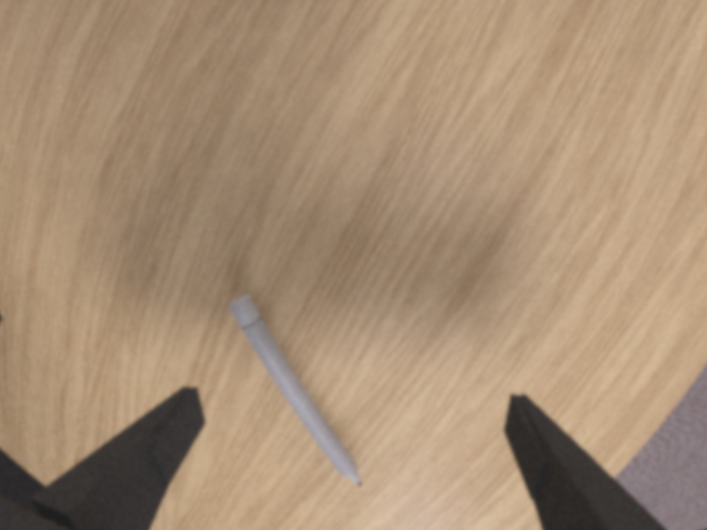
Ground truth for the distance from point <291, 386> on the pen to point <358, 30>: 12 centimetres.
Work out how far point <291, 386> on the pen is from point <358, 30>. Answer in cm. 12
